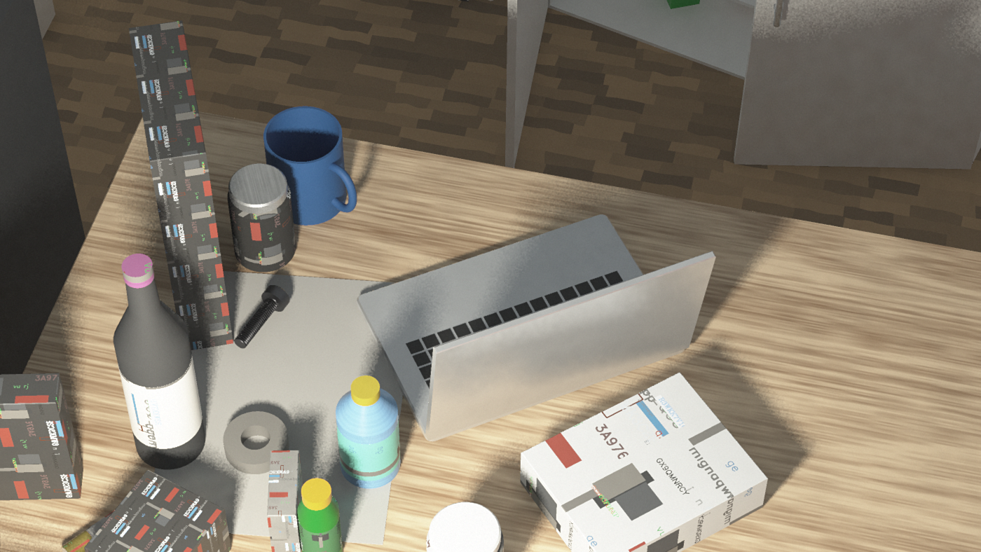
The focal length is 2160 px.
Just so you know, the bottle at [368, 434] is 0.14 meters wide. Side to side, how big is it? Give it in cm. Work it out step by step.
Real span: about 14.0 cm (as stated)
No estimate is needed, so the answer is 14.0 cm.
